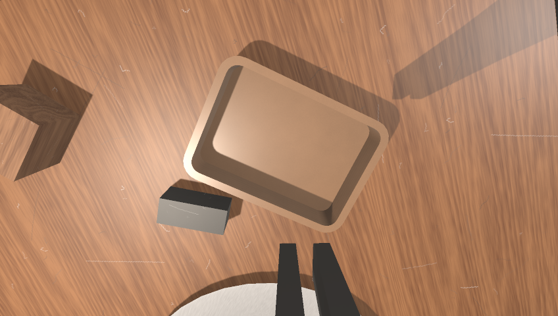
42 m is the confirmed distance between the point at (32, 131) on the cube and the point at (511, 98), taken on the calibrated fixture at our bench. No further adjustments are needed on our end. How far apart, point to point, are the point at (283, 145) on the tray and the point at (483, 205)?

roughly 0.187 m

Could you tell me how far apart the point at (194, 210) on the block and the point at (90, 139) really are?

Straight line: 0.107 m.

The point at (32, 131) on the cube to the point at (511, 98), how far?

42 m can't be right. It looks like about 0.358 m.

